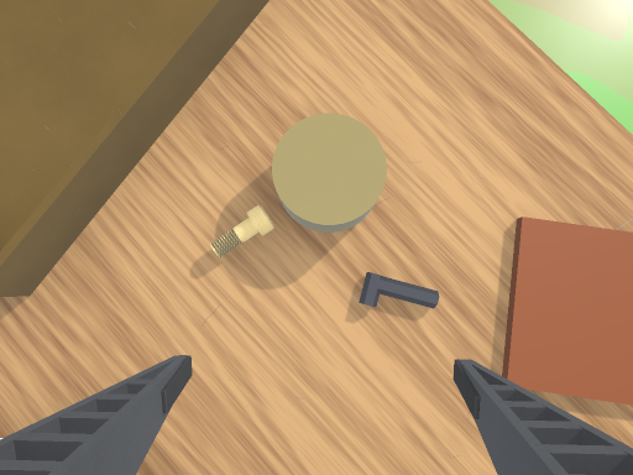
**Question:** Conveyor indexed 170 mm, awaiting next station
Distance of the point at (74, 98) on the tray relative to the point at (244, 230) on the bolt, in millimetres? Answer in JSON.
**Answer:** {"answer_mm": 130}

